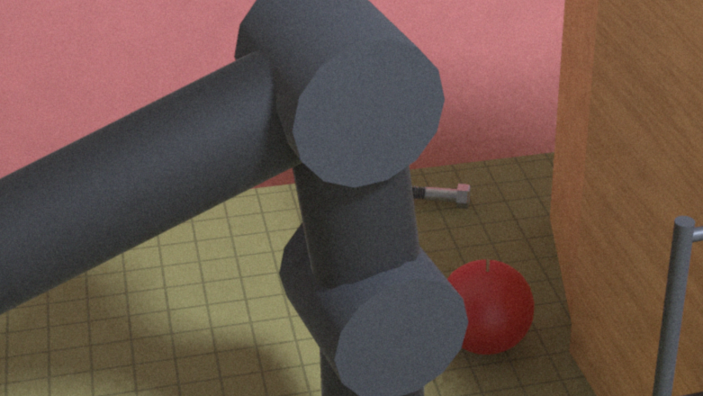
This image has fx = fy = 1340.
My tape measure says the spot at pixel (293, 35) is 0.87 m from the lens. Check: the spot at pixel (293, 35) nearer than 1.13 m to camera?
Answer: yes
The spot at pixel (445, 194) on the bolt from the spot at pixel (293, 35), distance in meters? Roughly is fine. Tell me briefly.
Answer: I get 0.64 m.
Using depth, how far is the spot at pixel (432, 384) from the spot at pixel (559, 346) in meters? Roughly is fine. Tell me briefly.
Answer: It comes to 0.13 m.
